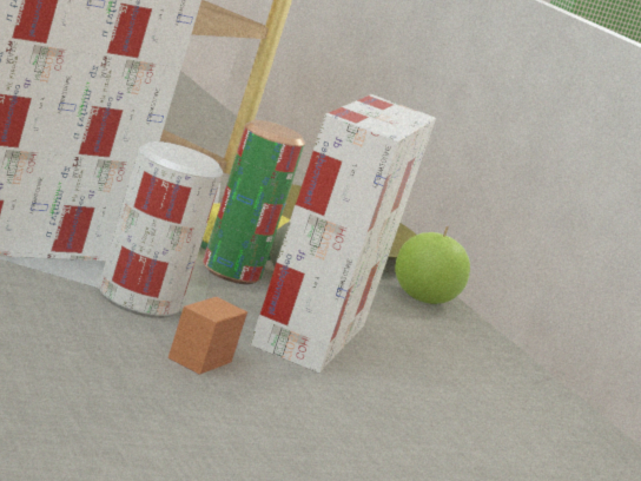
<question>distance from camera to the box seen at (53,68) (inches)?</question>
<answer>43.8 inches</answer>
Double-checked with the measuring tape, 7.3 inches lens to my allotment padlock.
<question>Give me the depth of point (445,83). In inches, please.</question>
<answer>73.4 inches</answer>
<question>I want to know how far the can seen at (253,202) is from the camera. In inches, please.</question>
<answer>49.1 inches</answer>
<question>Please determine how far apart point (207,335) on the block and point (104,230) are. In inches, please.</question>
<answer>7.8 inches</answer>
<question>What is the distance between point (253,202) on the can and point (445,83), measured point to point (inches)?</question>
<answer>26.5 inches</answer>
